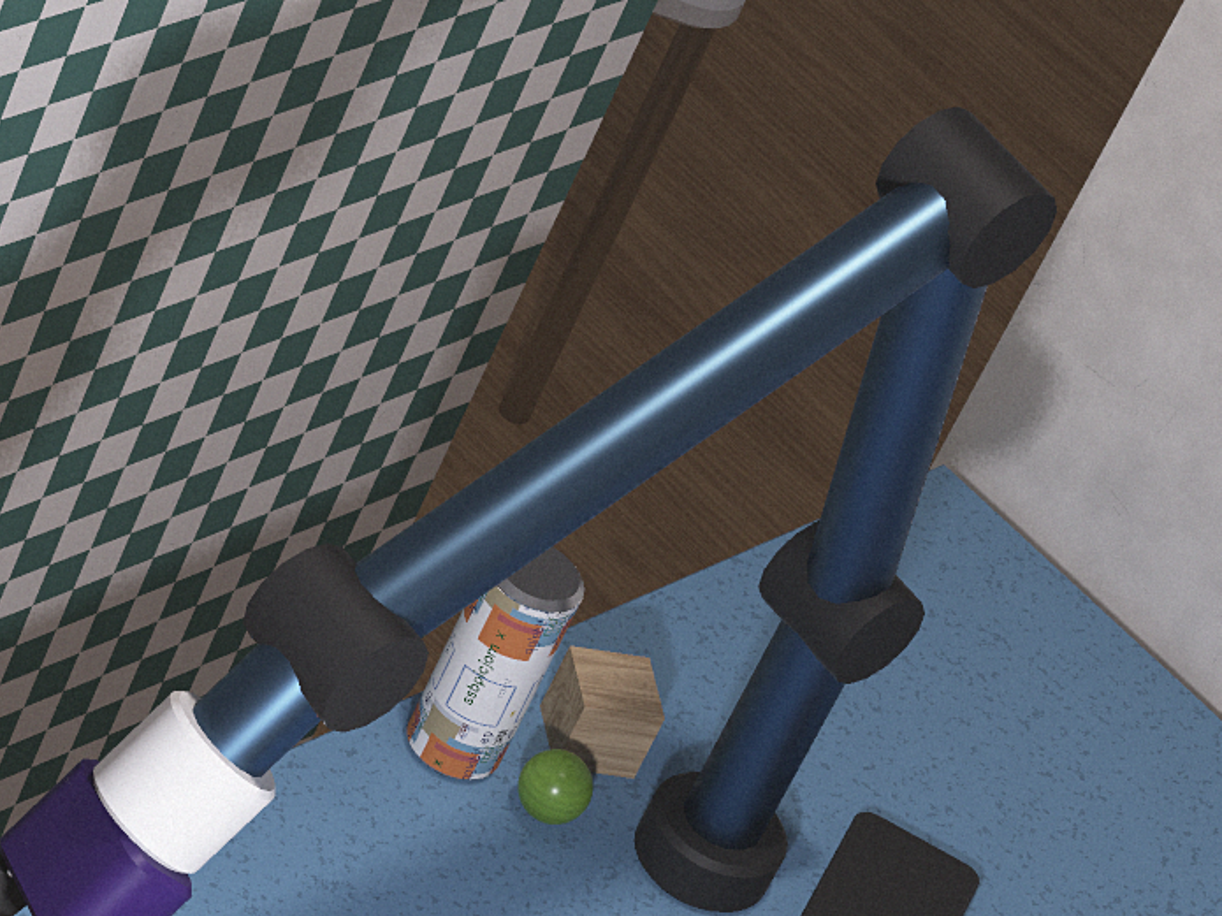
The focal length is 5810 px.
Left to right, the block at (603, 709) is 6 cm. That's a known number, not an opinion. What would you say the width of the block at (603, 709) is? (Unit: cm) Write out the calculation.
Actual size ≈ 6.0 cm (given)
No estimate is needed, so the answer is 6.0 cm.
